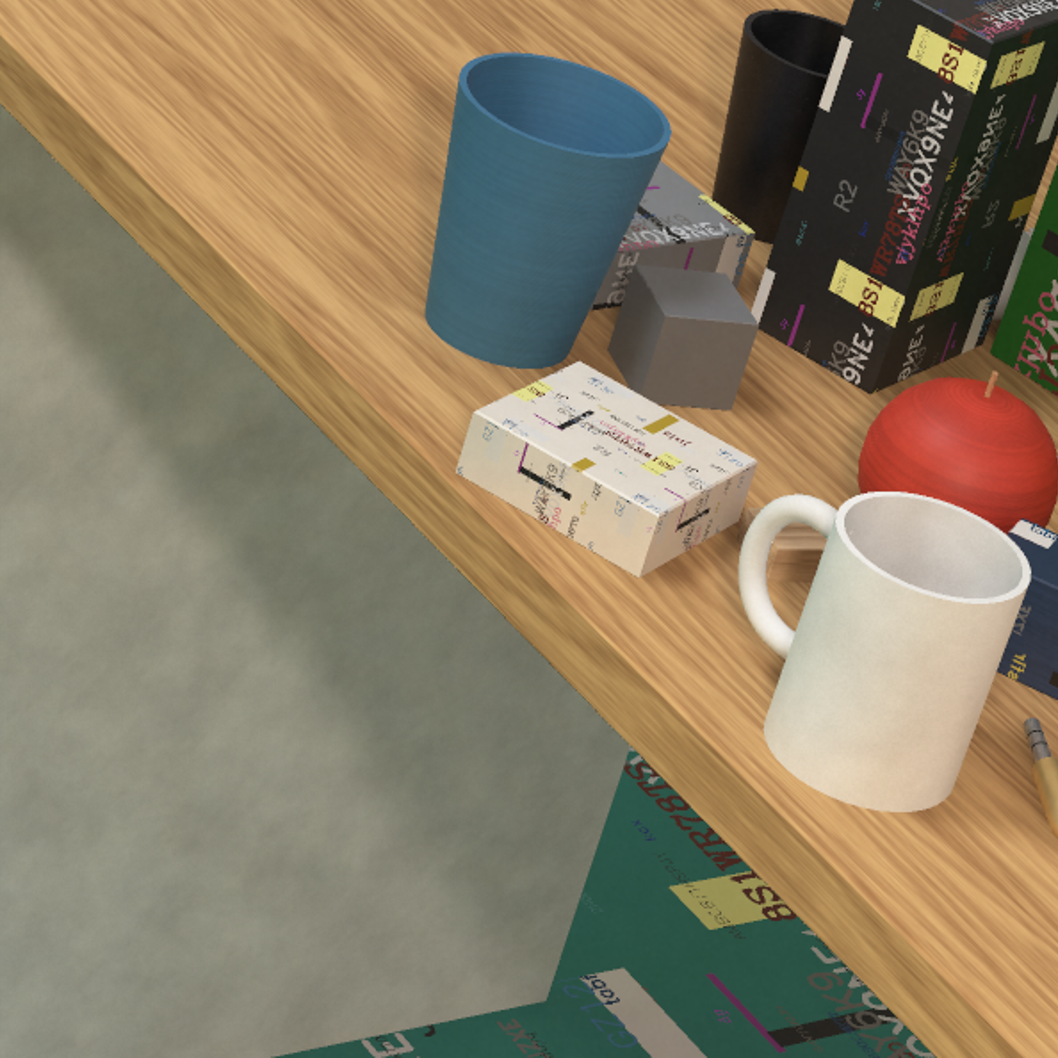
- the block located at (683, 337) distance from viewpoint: 1.73 m
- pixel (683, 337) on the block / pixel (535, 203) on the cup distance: 0.08 m
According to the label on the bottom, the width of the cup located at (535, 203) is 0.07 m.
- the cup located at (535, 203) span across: 0.07 m
